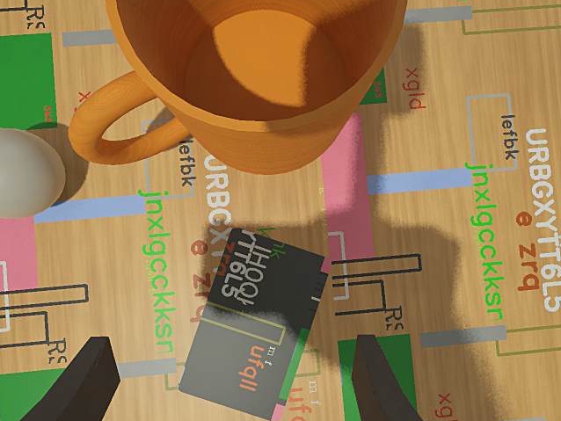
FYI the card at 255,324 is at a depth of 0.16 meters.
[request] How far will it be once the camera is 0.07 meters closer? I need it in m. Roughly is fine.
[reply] 0.09 meters
